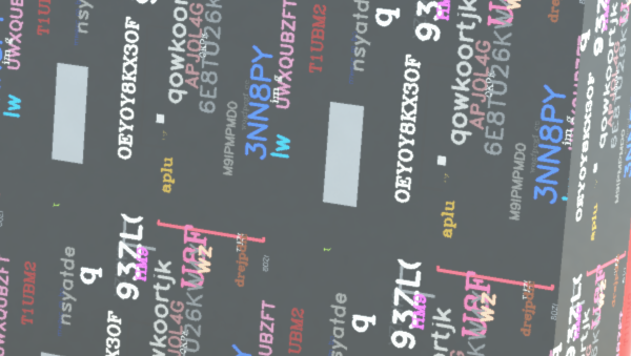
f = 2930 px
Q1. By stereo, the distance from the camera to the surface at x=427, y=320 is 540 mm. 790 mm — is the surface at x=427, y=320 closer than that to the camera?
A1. Yep

